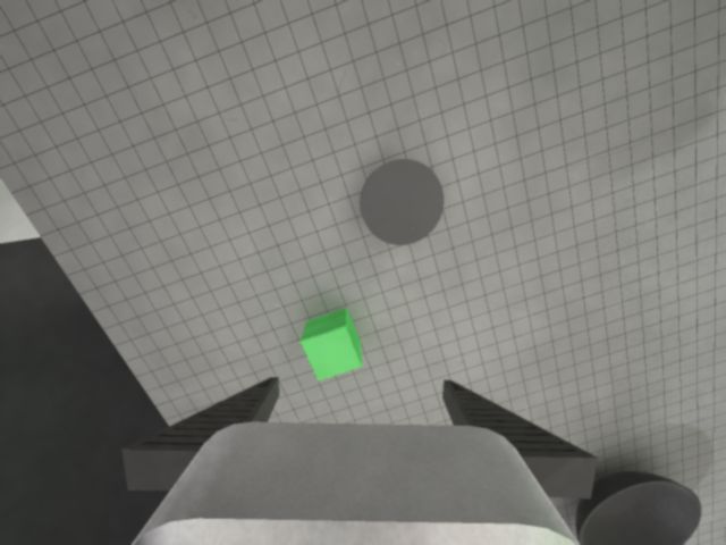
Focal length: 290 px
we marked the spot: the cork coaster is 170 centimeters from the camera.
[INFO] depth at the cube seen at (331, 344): 17.7 centimeters
